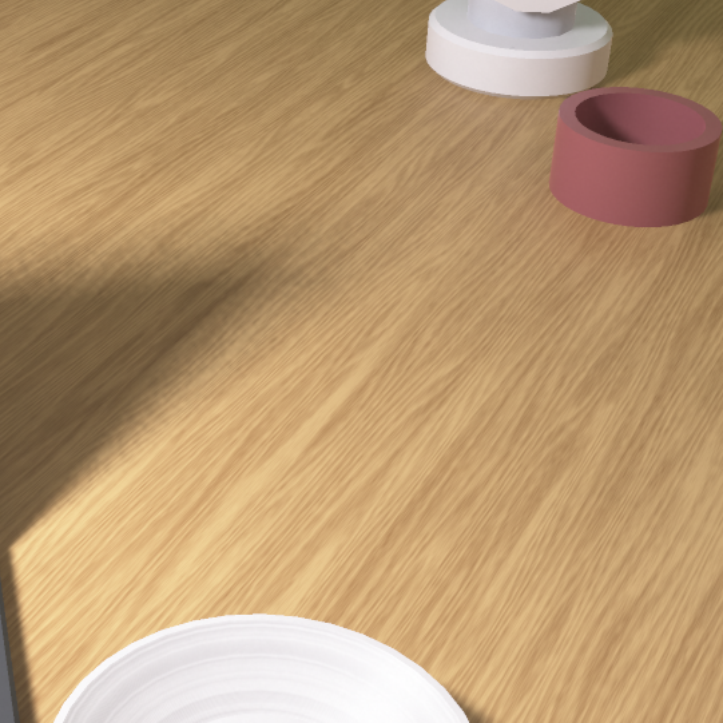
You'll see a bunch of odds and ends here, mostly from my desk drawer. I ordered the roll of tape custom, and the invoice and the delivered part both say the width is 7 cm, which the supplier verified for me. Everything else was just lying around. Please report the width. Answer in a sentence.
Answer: The span of the roll of tape from edge to edge is 7 cm.
